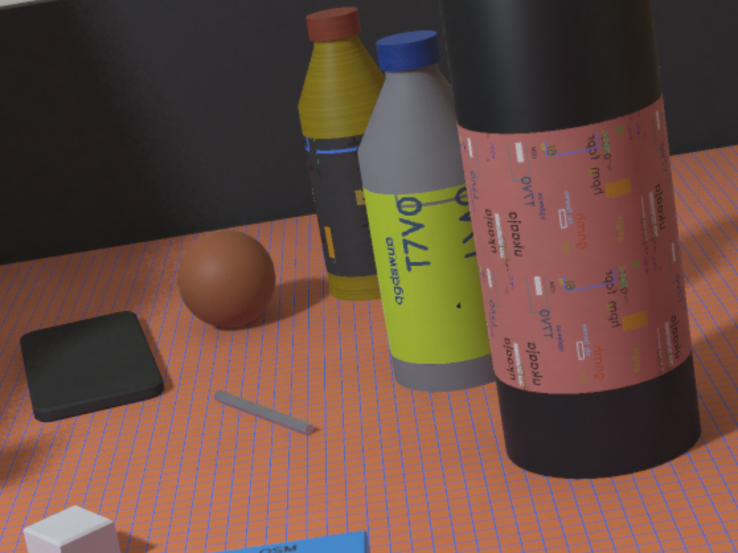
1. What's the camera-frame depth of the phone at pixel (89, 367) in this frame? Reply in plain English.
Estimated at 104.6 centimetres.
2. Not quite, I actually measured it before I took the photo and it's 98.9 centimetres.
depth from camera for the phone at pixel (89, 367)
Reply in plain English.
From what you told me, 98.9 centimetres.
